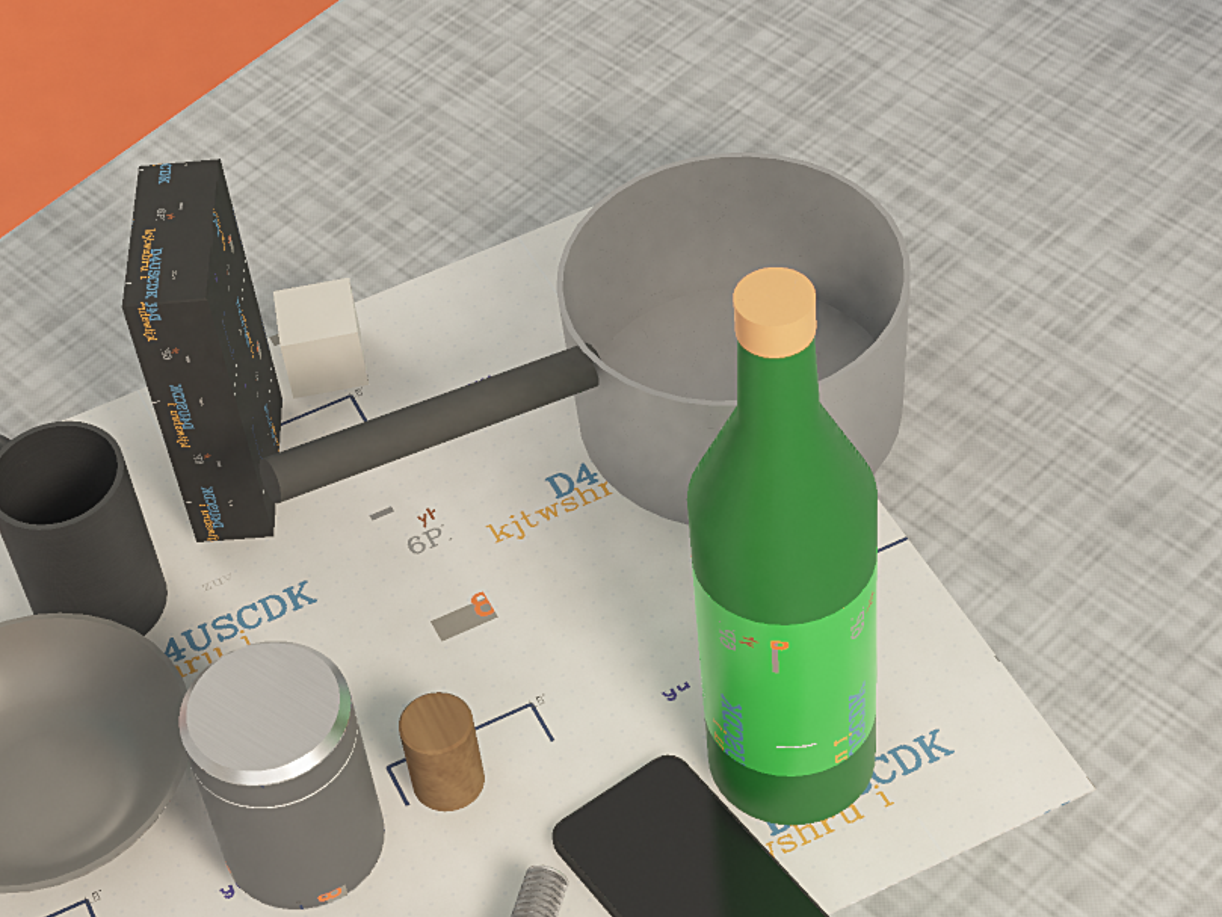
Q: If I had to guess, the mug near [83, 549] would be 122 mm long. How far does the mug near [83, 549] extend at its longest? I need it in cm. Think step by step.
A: Depth ≈ 122.4 cm
Edge pixels: (37, 426), (102, 616)
Apparent span = √((102 - 37)² + (616 - 426)²) = 201 px
Focal length ≈ 2560 px
Real span = depth × apparent span / focal length = 122.4 × 201 / 2560 = 9.6 cm
